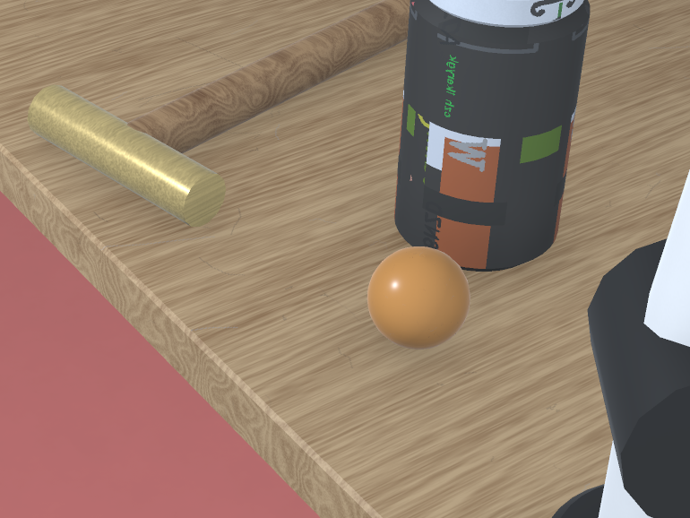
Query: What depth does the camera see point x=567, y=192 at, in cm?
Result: 79 centimetres
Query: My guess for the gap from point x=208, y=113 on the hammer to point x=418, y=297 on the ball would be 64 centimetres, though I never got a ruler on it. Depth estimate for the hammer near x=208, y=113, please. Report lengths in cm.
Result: 79.5 centimetres
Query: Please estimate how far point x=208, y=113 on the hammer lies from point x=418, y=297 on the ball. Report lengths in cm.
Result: 18.7 centimetres
